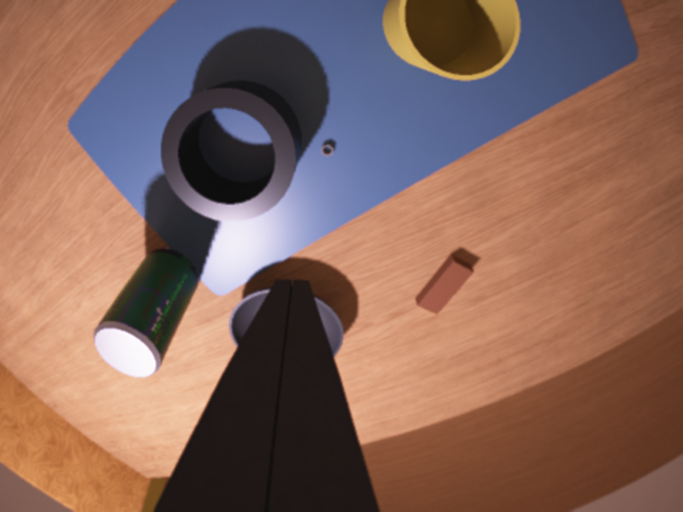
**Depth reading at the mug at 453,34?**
25 centimeters.

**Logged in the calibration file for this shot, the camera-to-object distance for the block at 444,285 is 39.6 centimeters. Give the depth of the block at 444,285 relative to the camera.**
39.6 centimeters.

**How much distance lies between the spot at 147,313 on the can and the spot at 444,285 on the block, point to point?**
30 centimeters.

